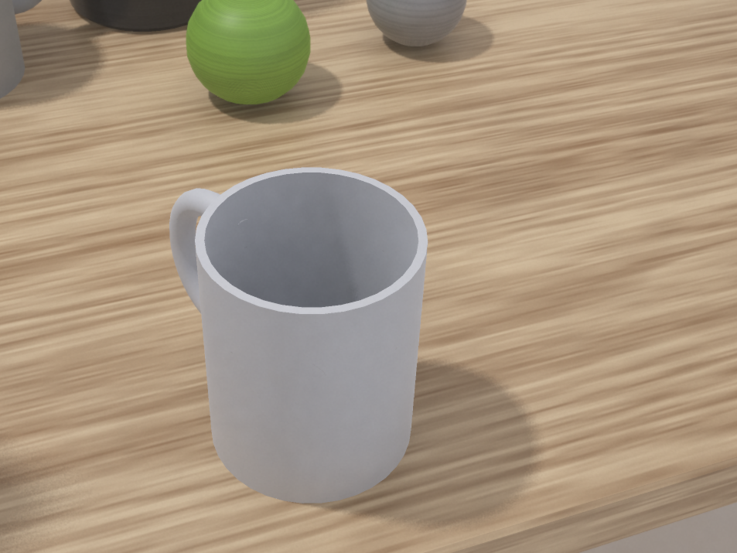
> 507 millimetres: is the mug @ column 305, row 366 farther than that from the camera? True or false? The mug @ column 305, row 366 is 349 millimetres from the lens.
false
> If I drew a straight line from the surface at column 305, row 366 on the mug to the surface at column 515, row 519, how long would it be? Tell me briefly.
Straight line: 101 millimetres.
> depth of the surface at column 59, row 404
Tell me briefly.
It's 425 millimetres away.
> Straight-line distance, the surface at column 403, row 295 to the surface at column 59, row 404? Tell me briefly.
Straight line: 156 millimetres.
